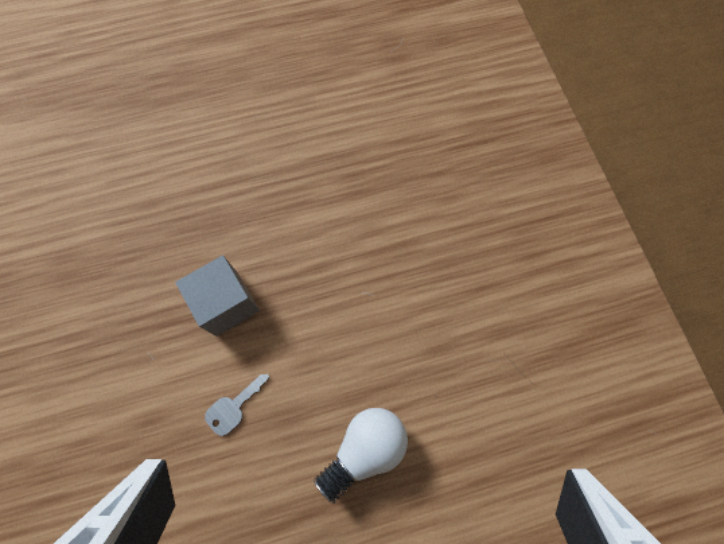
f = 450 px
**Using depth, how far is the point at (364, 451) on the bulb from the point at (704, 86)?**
147 centimeters

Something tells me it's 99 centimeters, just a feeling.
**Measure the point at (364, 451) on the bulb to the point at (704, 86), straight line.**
147 centimeters

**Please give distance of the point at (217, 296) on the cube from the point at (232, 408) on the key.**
6.4 centimeters

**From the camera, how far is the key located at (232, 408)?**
25.5 centimeters

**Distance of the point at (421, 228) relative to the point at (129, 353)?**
19.4 centimeters

